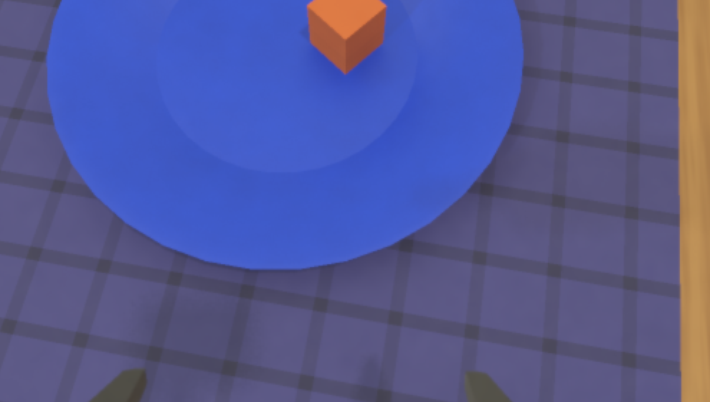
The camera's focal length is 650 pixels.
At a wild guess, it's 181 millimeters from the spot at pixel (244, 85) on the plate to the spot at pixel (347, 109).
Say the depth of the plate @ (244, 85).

295 millimeters

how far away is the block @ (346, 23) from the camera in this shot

273 millimeters

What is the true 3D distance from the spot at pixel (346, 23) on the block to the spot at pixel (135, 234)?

127 millimeters

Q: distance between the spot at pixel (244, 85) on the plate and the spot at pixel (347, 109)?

49 millimeters

